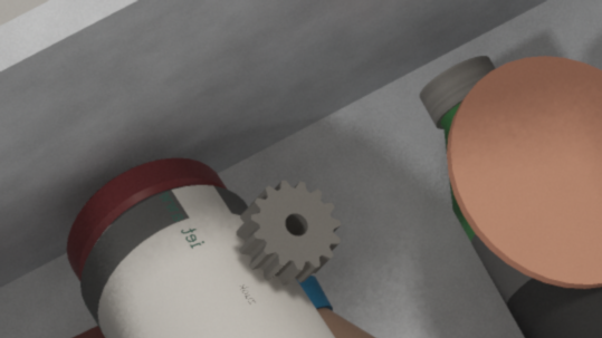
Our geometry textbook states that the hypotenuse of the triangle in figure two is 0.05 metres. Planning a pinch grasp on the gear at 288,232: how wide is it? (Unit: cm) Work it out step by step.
Distance ~ 132.7 cm
Edge pixels: (251, 269), (319, 201)
Span in the image = sqrt((319 - 251)**2 + (269 - 201)**2) = 96 px
Focal length ~ 3830 px
Physical span = distance * span in the image / focal length = 132.7 * 96 / 3830 = 3.3 cm
